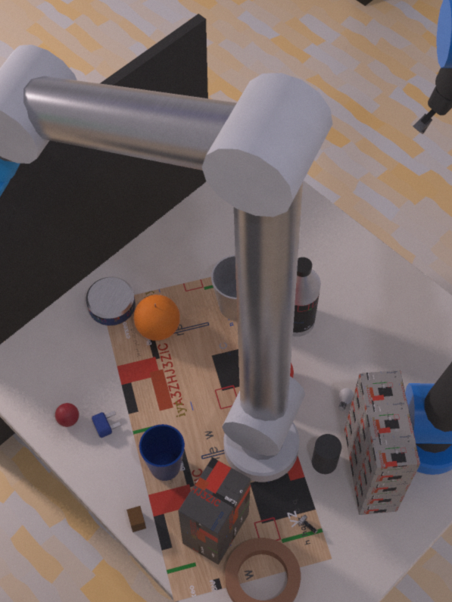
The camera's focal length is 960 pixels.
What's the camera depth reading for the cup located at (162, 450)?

approx. 5.1 ft

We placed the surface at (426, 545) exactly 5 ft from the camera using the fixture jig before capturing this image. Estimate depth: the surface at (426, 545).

5 ft

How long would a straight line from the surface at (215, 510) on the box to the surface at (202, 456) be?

approx. 0.7 ft

